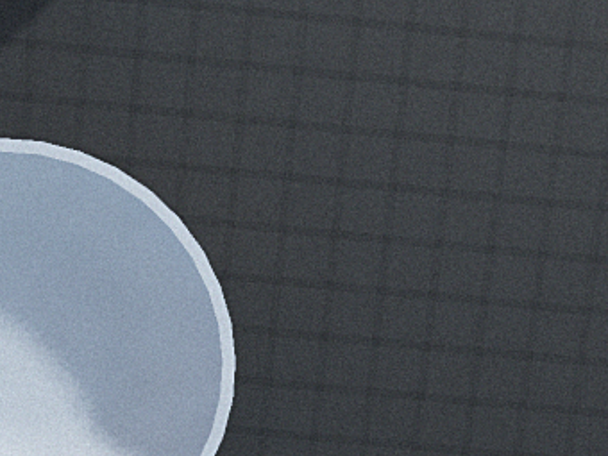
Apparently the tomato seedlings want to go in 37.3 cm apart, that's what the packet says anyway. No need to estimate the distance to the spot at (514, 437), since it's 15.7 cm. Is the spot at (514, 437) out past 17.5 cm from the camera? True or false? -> false
